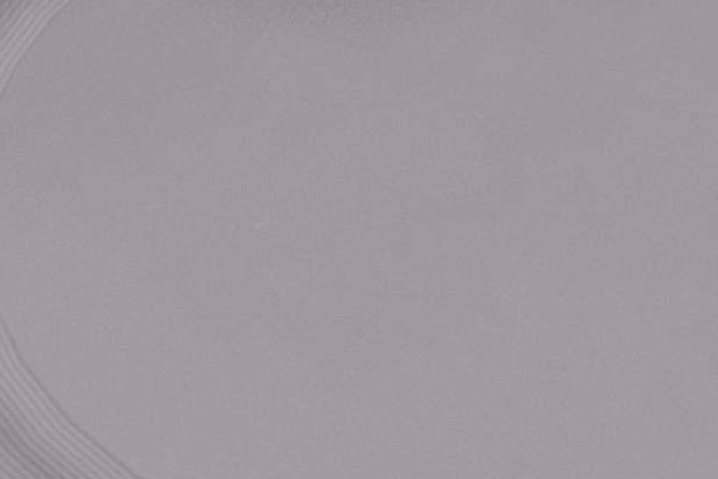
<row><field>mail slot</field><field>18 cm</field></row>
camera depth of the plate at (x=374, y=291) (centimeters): 21.6
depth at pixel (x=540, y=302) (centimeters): 21.5
